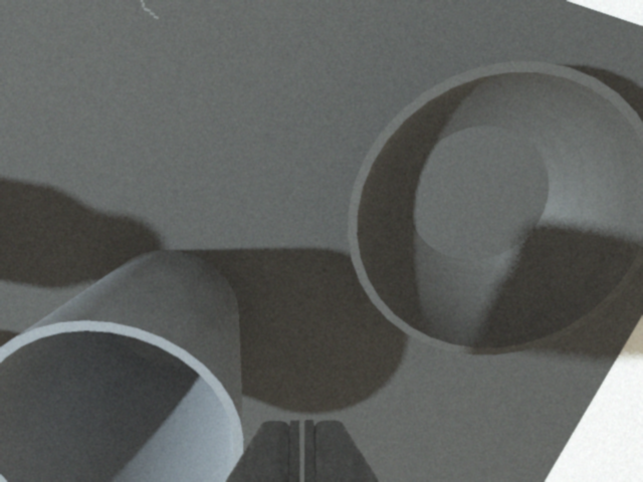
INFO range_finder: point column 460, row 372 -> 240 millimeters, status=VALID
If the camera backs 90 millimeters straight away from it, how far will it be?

330 millimeters

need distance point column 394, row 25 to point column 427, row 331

107 millimeters

